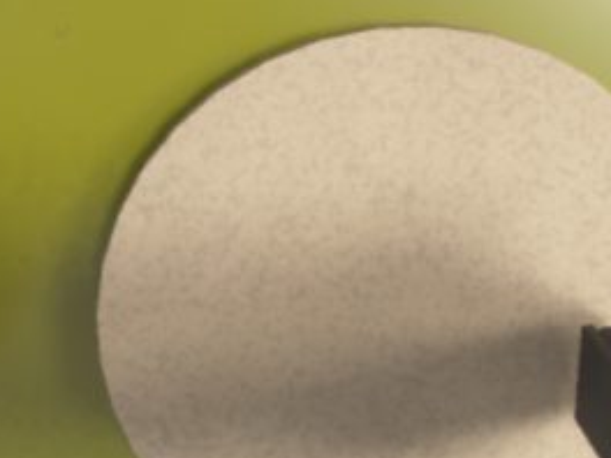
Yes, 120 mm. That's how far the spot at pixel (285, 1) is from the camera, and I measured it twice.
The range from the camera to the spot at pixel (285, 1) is 120 mm.
